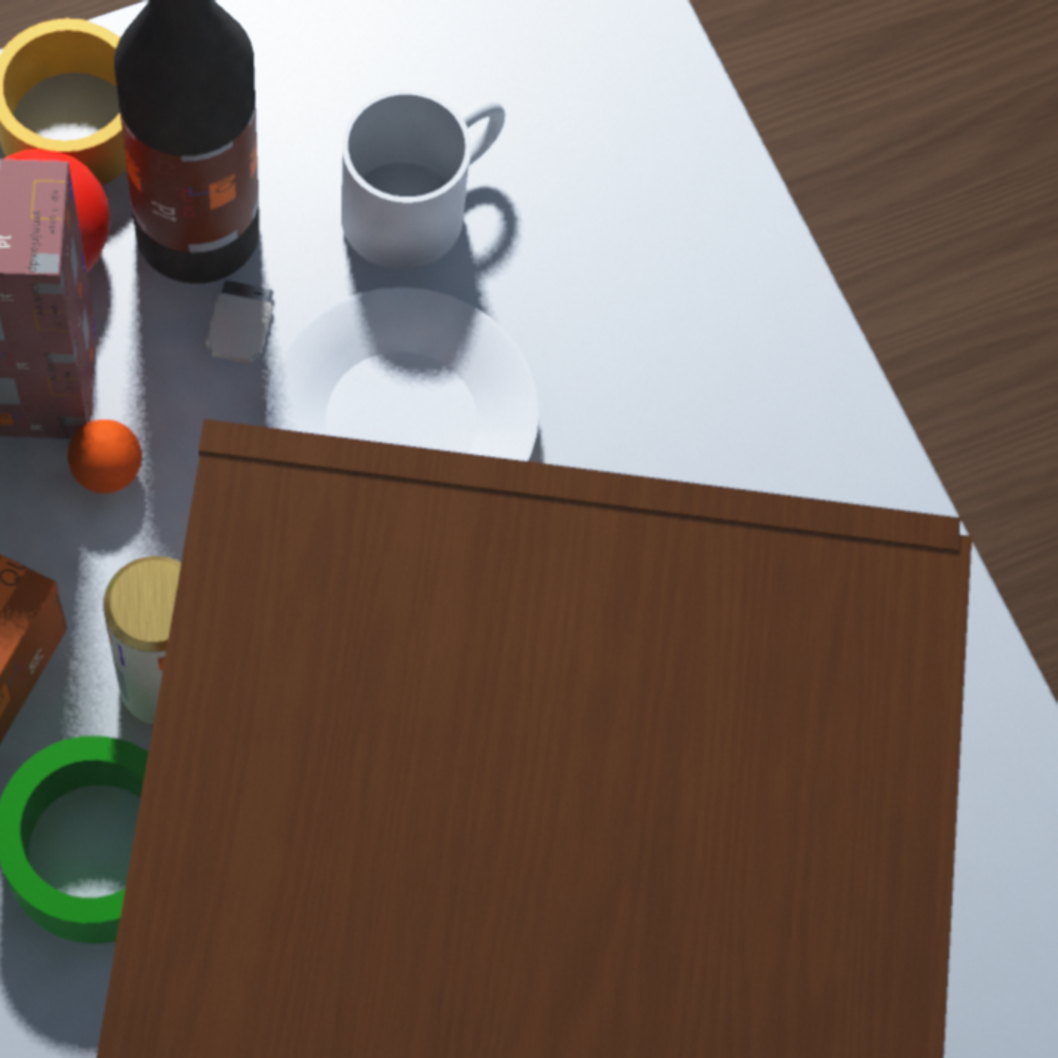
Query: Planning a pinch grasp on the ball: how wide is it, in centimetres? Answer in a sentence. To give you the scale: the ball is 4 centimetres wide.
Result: The width of the ball is 4 centimetres.
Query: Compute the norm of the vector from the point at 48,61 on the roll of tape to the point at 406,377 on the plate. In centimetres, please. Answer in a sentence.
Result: The vector from the point at 48,61 on the roll of tape to the point at 406,377 on the plate has a length of 29 centimetres.
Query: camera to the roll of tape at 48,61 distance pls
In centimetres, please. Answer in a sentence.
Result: Measured from the camera, the roll of tape at 48,61 is 153 centimetres away.
